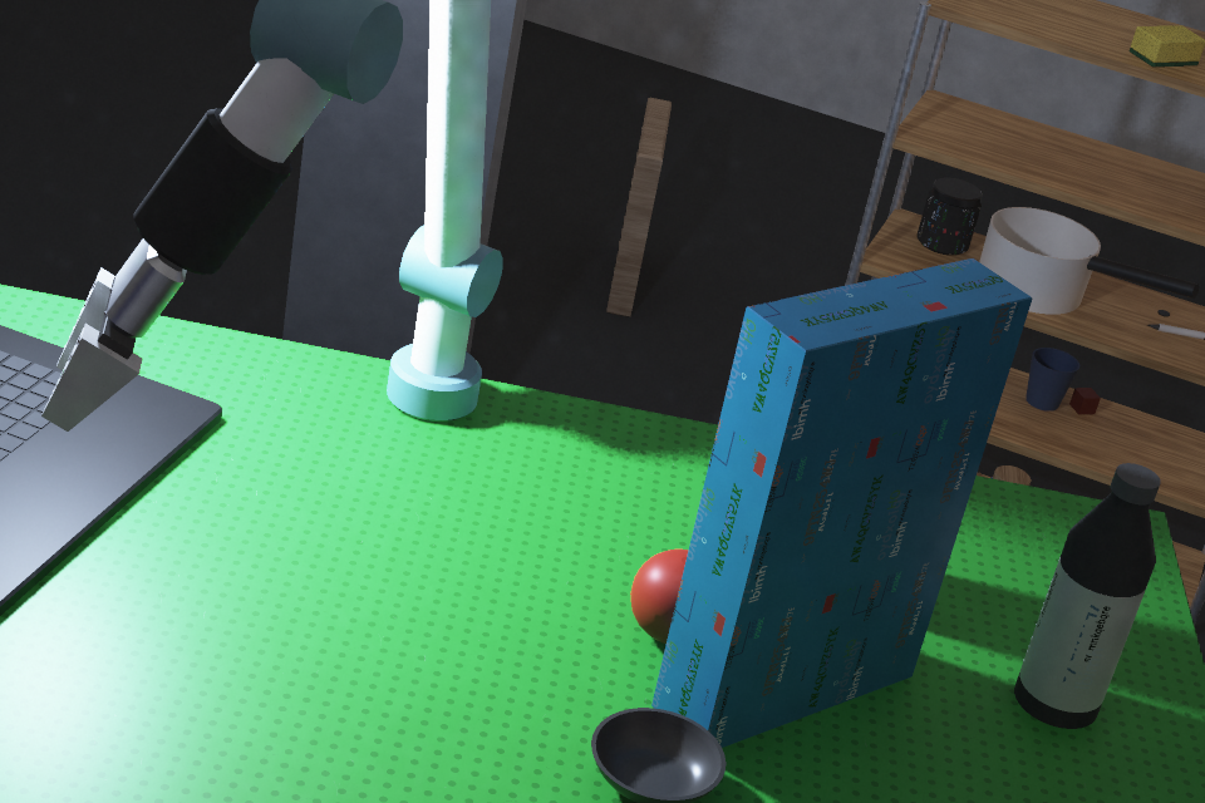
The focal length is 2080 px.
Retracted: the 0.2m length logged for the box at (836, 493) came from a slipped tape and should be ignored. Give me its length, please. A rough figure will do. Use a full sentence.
Along its longest axis, the box at (836, 493) measures 0.3m.
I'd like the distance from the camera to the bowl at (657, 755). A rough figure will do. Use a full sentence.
In camera coordinates, the bowl at (657, 755) has a depth of 1.3m.
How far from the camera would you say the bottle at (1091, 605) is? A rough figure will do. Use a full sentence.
Along the camera's viewing axis, the bottle at (1091, 605) is 1.4m out.
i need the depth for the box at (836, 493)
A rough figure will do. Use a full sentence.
Seen from the camera, the box at (836, 493) lies at a depth of 1.3m.
